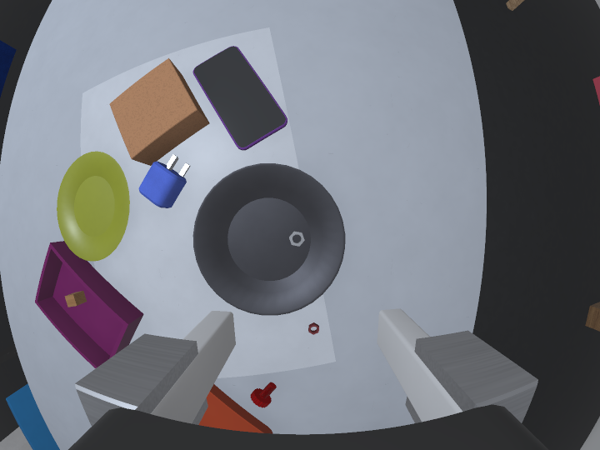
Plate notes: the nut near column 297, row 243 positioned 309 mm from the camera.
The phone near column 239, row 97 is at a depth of 305 mm.
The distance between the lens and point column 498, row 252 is 1125 mm.
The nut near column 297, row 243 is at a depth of 309 mm.
